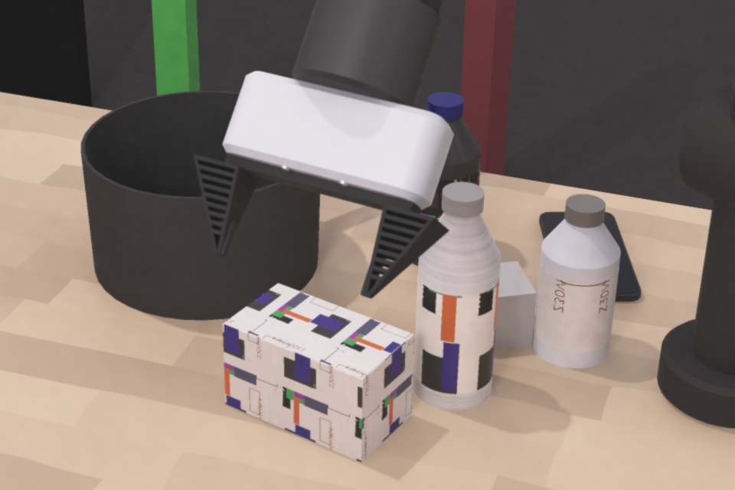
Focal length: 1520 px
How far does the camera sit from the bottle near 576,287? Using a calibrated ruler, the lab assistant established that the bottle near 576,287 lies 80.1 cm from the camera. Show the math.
Depth ~ 80.1 cm (from the question)
There's nothing to calculate: the depth is 80.1 cm.
